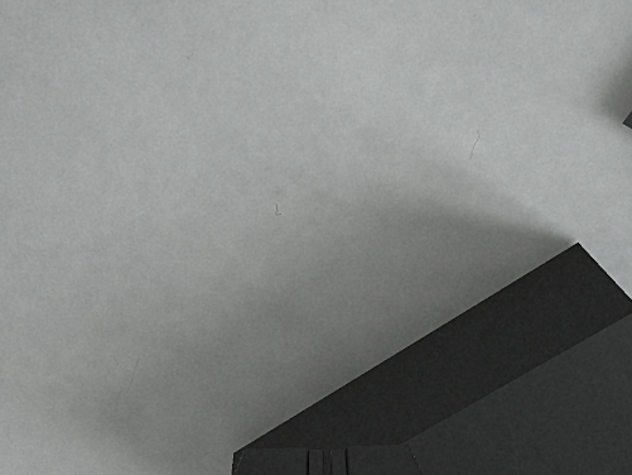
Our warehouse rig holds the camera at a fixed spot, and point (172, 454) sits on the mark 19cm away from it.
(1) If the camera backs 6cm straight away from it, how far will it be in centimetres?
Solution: 25cm
